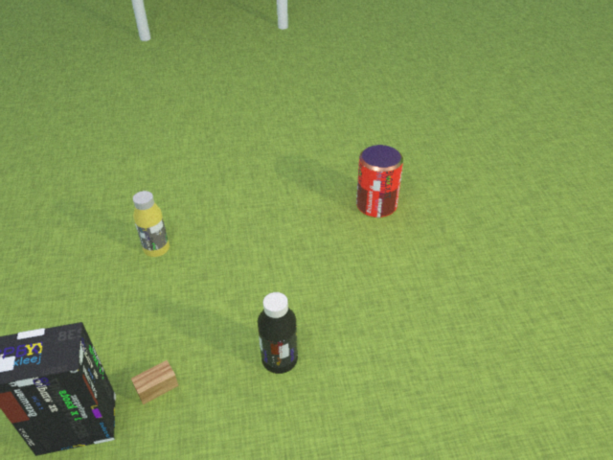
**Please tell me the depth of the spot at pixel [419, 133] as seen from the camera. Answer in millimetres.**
roughly 1197 mm

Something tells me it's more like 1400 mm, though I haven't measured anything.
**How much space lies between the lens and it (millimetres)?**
roughly 1197 mm

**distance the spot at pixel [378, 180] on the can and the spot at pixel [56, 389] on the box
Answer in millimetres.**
roughly 572 mm

